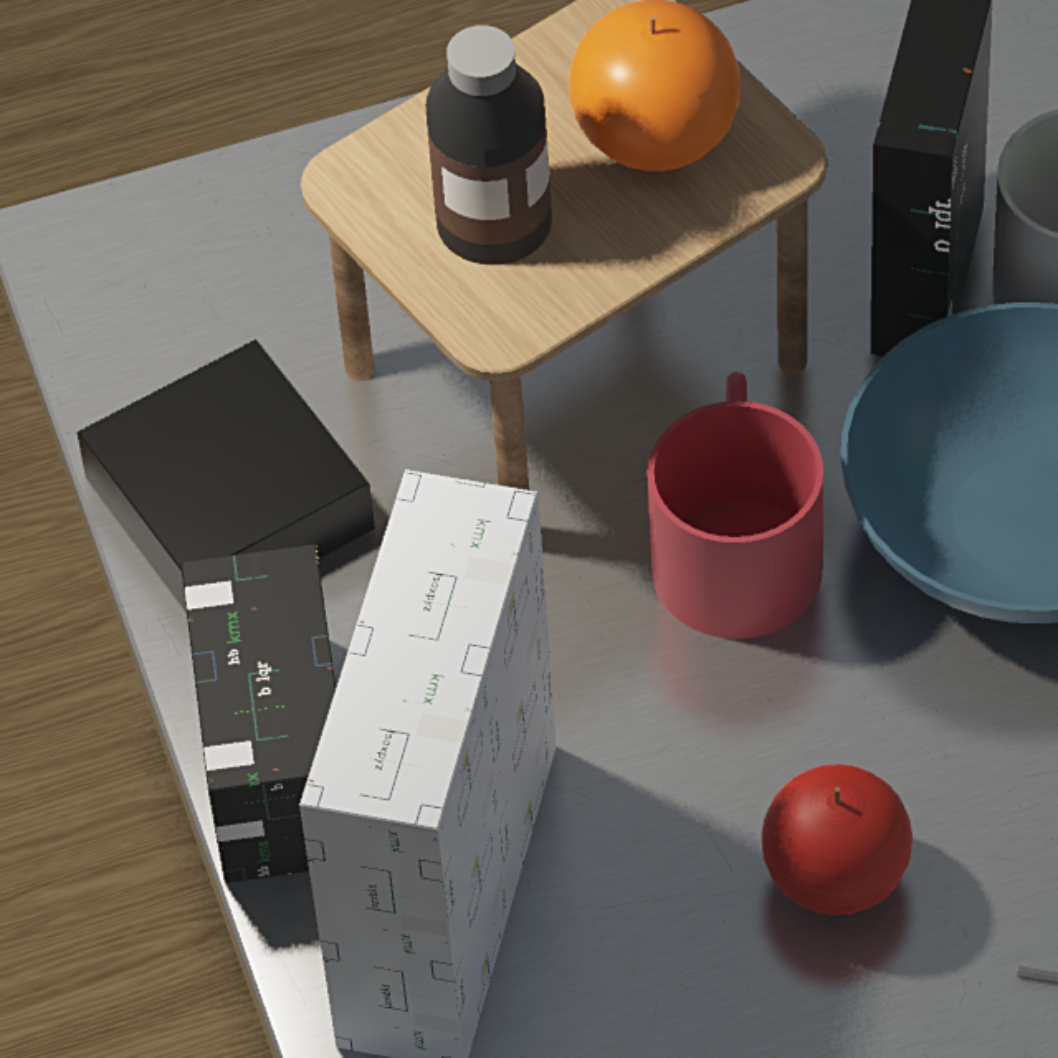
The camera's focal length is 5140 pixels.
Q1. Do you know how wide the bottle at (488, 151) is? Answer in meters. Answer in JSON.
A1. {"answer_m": 0.05}

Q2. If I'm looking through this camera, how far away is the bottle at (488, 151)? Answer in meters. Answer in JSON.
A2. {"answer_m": 2.29}

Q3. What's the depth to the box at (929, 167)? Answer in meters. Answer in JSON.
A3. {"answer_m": 2.39}

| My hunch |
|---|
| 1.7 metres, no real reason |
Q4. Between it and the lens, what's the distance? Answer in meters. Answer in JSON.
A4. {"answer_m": 2.39}

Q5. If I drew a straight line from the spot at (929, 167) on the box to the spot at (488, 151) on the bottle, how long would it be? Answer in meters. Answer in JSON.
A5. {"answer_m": 0.22}

